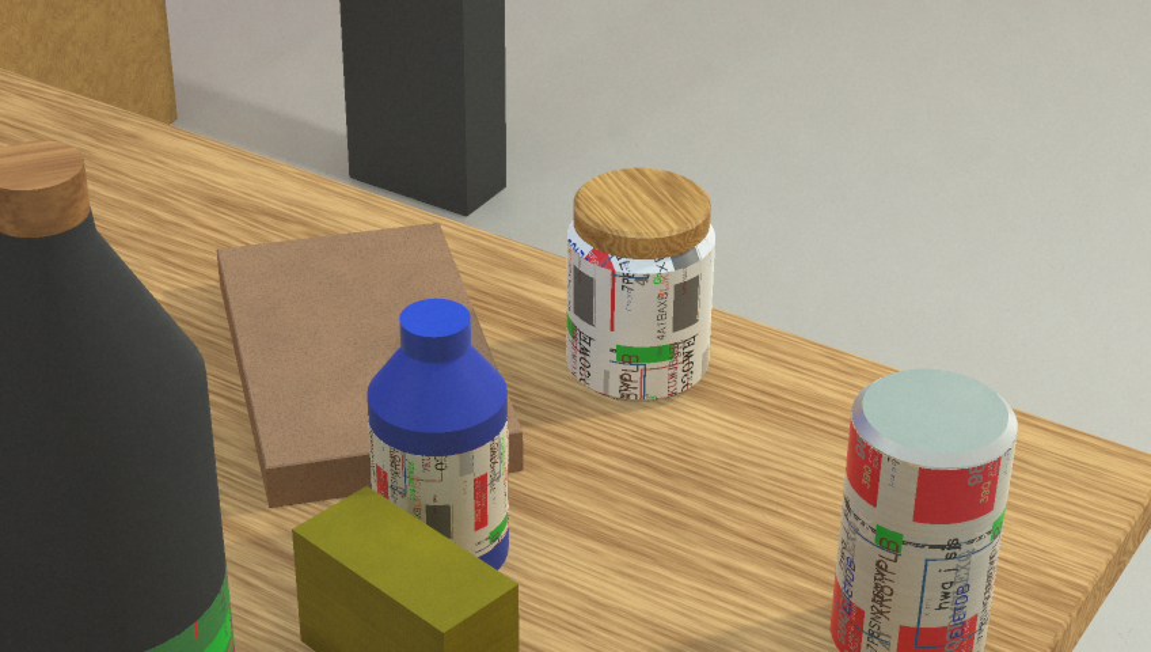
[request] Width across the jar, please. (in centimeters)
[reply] In reality, the jar is 7 cm wide.
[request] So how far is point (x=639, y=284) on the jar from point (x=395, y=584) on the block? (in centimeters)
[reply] The Euclidean distance from point (x=639, y=284) on the jar to point (x=395, y=584) on the block measures 23.2 cm.
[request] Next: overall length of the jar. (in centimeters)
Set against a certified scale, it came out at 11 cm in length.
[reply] Along its longest axis, the jar measures 11 cm.
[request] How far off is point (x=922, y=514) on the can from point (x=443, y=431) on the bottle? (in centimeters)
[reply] The direct distance between point (x=443, y=431) on the bottle and point (x=922, y=514) on the can works out to 19.4 cm.
